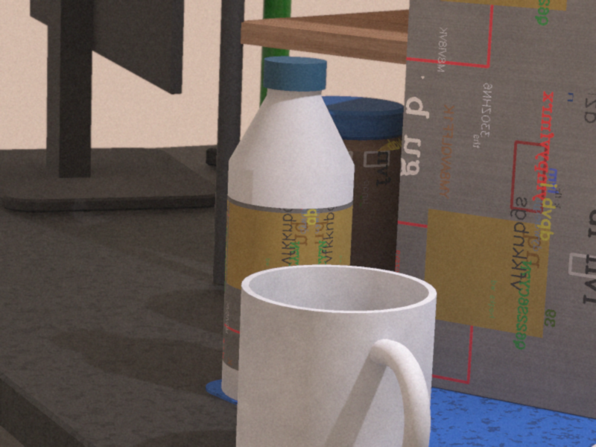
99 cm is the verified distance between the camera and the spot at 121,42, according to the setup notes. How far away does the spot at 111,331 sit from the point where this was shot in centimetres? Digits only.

76

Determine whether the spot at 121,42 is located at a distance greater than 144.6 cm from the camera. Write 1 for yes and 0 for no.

0

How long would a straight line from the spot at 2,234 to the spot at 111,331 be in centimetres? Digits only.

20.5

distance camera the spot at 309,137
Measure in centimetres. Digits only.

64.4

